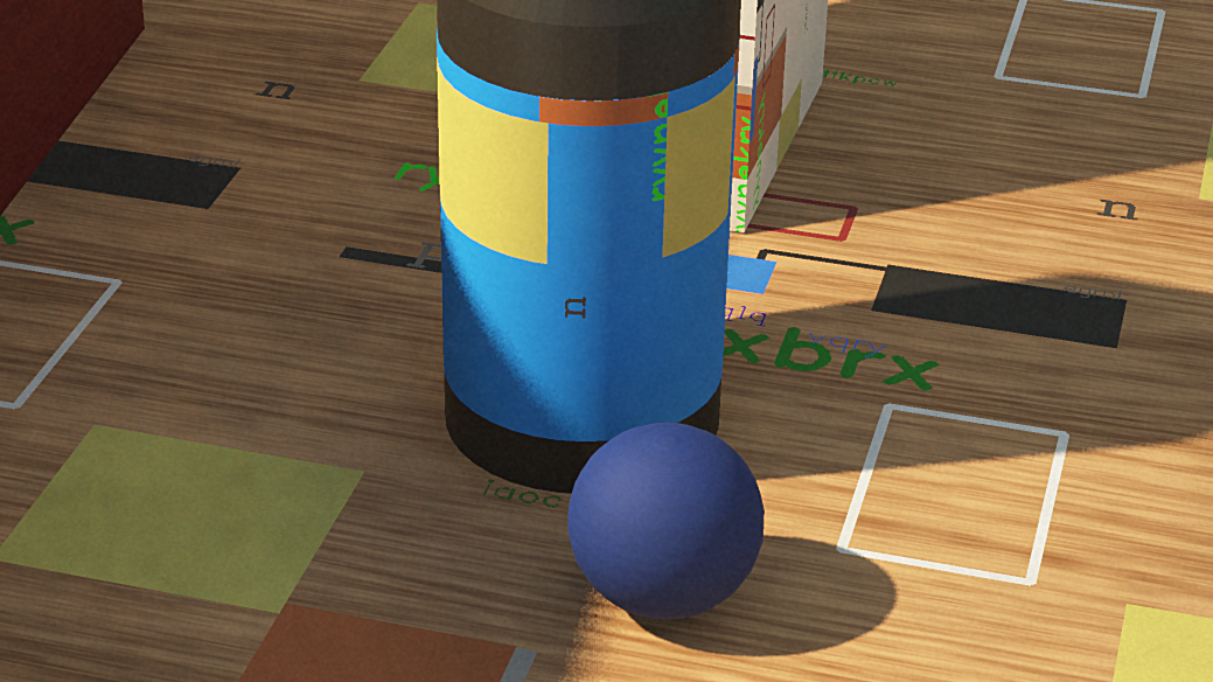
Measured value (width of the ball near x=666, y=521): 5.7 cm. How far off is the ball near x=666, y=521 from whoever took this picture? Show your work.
Actual span: about 5.7 cm, as given
Edge pixels: (569, 514), (762, 527)
Span in pixels = sqrt((762 - 569)^2 + (527 - 514)^2) = 193 px
Focal length: about 2630 px
Distance from the camera = focal length * actual span / span in pixels = 2630 * 5.7 / 193 = 77.7 cm
